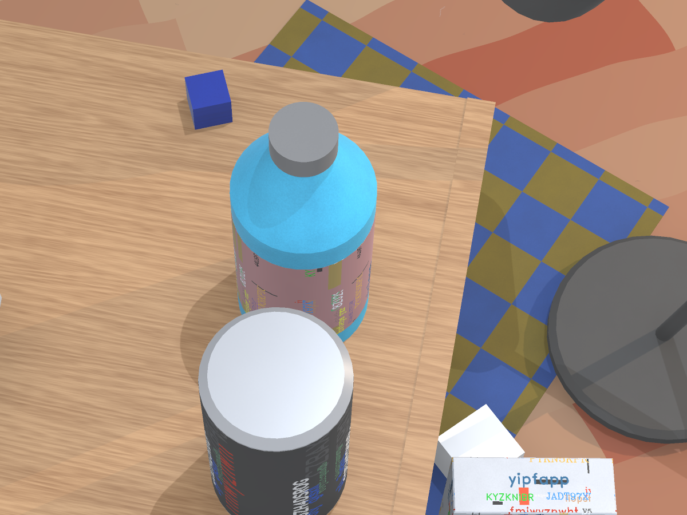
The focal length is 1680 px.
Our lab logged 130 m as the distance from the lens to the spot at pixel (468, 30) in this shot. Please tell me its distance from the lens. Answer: I think there's been a mix-up: it looks like 134.1 cm, not 130 m.
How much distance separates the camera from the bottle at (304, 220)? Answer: 73.6 cm
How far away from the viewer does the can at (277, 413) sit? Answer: 70.1 cm
